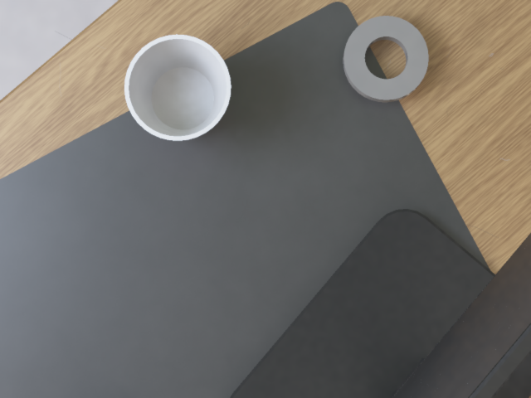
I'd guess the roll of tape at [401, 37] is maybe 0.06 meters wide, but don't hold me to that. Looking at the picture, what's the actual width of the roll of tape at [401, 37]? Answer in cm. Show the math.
Distance from the camera ≈ 147.1 cm
Endpoints: (355, 89), (416, 28)
Apparent size = sqrt((416 - 355)^2 + (89 - 28)^2) = 86 px
Focal length ≈ 1980 px
Actual size = distance from the camera * apparent size / focal length = 147.1 * 86 / 1980 = 6.4 cm
